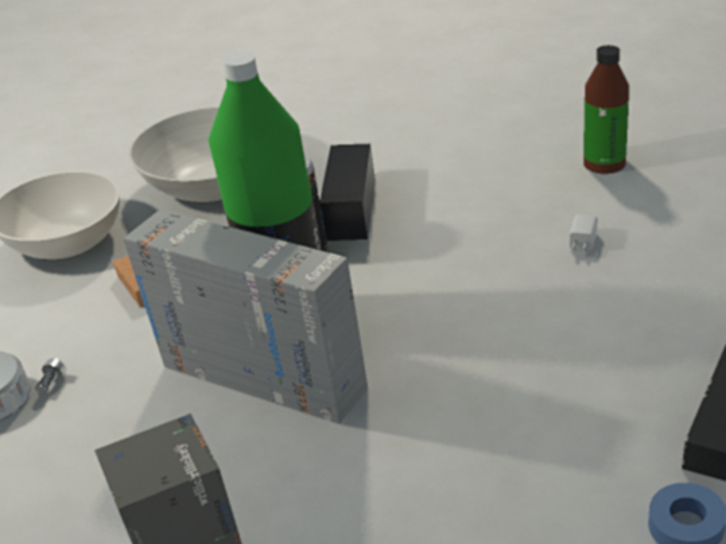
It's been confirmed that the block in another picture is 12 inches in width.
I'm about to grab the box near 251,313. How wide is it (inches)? Approx. 9 inches
